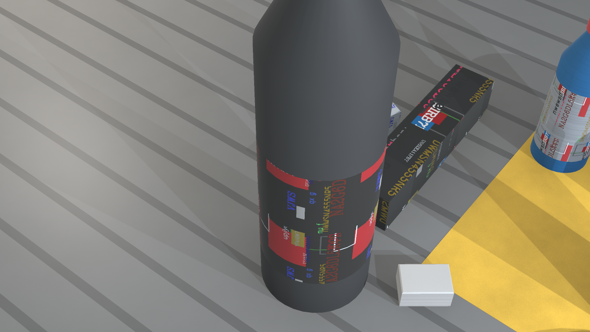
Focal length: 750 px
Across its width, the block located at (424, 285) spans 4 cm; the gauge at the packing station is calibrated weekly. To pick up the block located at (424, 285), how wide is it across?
4 cm
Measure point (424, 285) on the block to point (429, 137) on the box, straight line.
13 cm
